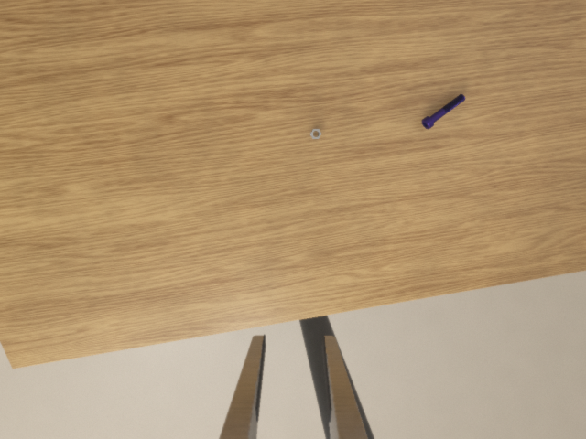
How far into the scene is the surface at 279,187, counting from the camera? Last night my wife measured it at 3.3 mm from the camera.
It looks closer to 325 mm, so I'd double-check that 3.3 mm.
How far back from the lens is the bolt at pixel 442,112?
313 mm
